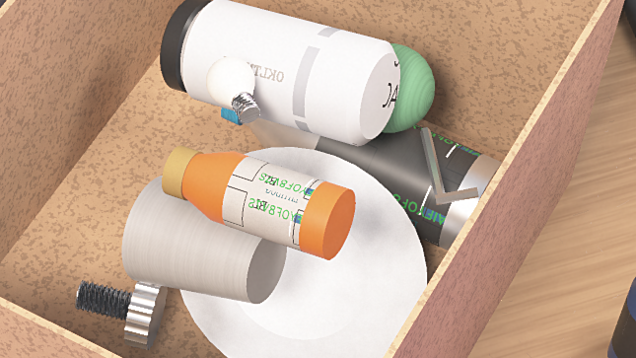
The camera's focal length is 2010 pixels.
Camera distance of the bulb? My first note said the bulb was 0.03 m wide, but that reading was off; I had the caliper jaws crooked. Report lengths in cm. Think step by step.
True size: about 2.7 cm
Edge pixels: (209, 94), (253, 87)
Apparent size = sqrt((253 - 209)^2 + (94 - 87)^2) = 45 px
Distance = focal length * true size / apparent size = 2010 * 2.7 / 45 = 120.6 cm
